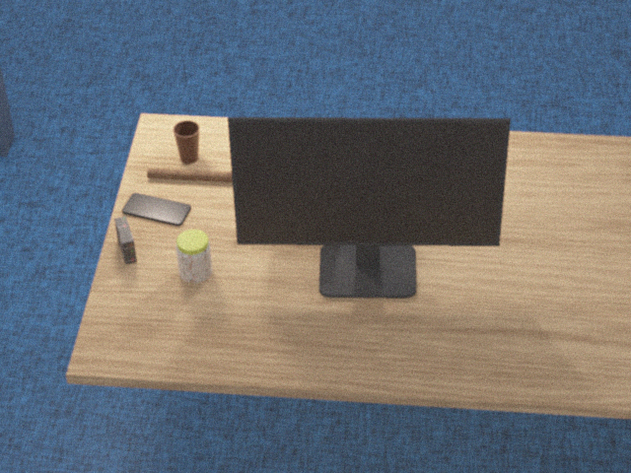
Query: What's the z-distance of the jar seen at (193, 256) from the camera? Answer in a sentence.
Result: That's 3.38 meters.
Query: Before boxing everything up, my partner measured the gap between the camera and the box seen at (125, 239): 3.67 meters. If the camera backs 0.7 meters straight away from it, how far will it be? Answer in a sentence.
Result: That comes to 4.37 meters.
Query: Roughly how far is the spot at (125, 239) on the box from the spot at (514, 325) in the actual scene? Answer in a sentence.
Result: It comes to 0.95 meters.
